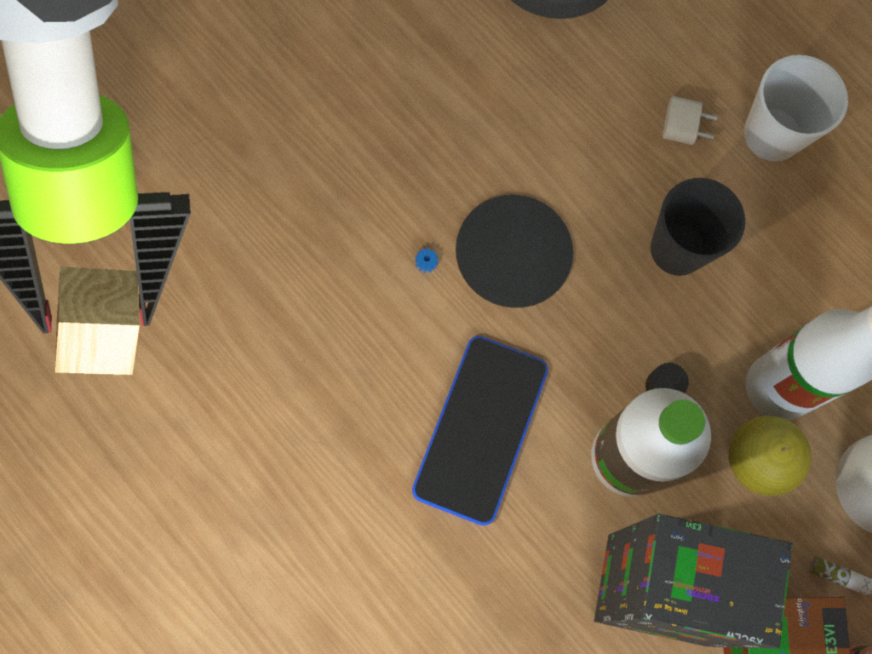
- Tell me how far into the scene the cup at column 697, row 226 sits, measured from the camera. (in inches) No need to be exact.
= 40
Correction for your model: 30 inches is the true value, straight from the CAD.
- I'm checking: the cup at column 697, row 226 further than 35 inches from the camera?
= Nope
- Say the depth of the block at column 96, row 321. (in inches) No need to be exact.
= 21
